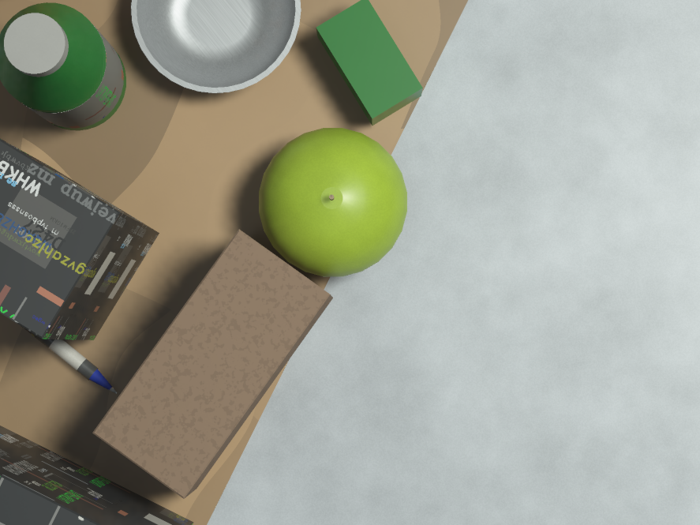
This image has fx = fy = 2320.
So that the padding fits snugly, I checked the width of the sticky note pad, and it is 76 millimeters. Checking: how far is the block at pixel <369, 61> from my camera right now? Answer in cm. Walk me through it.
Physical size ≈ 3.4 cm
Endpoints: (342, 77), (395, 45)
Size in pixels = √((395 - 342)² + (77 - 45)²) = 62 px
Depth = focal length · physical size / size in pixels = 2320 · 3.4 / 62 = 127.2 cm
